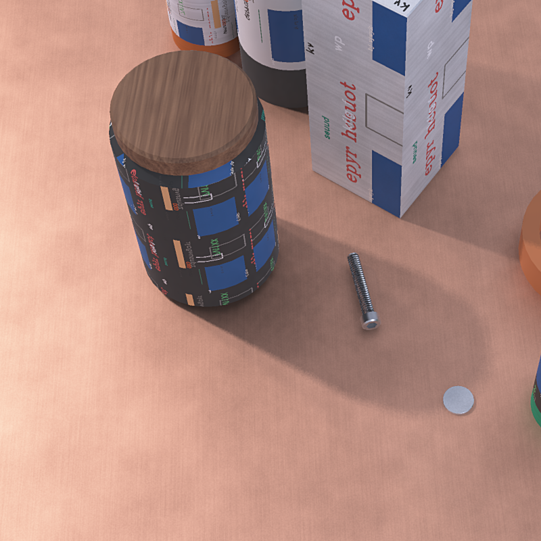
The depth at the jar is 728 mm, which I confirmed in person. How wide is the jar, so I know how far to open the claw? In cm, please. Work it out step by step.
Distance from the camera = 72.8 cm (as stated)
Edges: (126, 198), (269, 158)
Span in pixels = sqrt((269 - 126)^2 + (198 - 158)^2) = 148 px
Focal length ≈ 1260 px
True span = distance from the camera * span in pixels / focal length = 72.8 * 148 / 1260 = 8.6 cm
